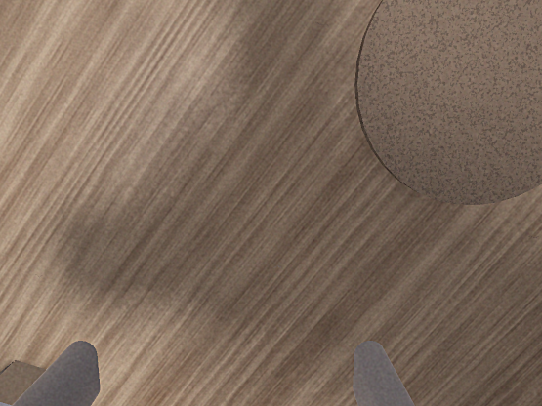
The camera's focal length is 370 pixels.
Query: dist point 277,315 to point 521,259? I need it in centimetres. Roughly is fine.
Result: It's about 10 centimetres.
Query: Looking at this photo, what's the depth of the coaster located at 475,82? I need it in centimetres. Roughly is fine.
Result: 13 centimetres from the camera.
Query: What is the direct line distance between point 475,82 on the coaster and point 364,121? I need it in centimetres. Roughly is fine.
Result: Somewhere around 4 centimetres.
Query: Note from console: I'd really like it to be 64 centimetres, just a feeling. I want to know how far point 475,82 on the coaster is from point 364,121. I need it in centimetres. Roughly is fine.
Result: Looks like 4 centimetres.
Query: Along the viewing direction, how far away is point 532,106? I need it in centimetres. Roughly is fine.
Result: Its depth is about 13 centimetres.
